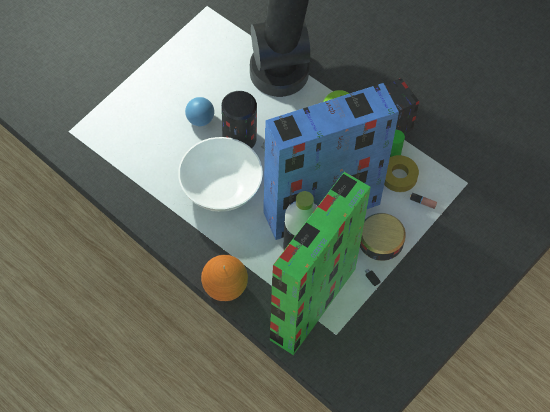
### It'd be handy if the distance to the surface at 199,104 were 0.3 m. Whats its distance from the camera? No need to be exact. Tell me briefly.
Close to 2.2 m.

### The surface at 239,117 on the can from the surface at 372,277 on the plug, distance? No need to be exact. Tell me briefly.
Approximately 0.4 m.

